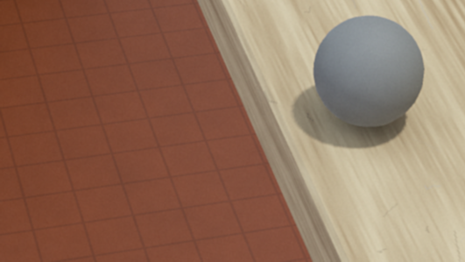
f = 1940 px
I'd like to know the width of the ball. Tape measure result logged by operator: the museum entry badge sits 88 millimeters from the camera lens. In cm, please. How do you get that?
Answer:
Distance ≈ 73.4 cm
Edges: (329, 109), (407, 31)
Apparent size = √((407 - 329)² + (109 - 31)²) = 110 px
Real size = distance × apparent size / focal length = 73.4 × 110 / 1940 = 4.2 cm
